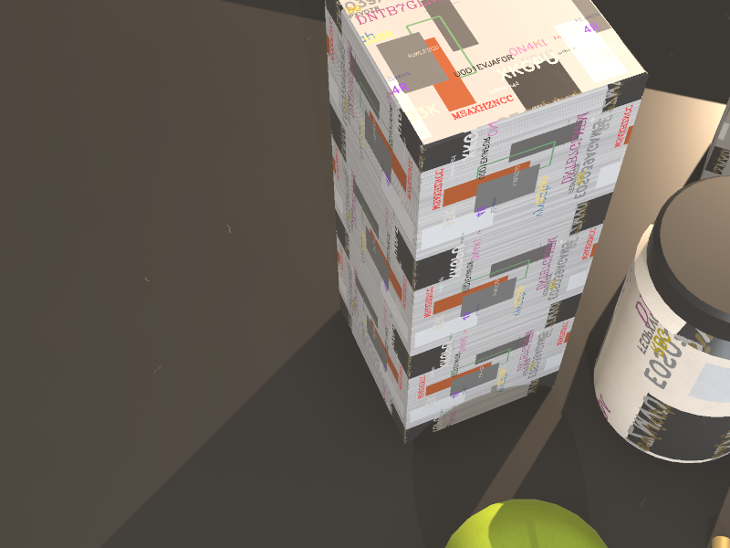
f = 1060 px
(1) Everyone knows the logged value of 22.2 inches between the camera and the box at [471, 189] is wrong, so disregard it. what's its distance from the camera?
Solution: 12.4 inches
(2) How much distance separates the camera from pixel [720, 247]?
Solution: 14.5 inches
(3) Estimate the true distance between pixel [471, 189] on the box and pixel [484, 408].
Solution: 6.4 inches
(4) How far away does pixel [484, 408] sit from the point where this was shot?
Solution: 17.9 inches
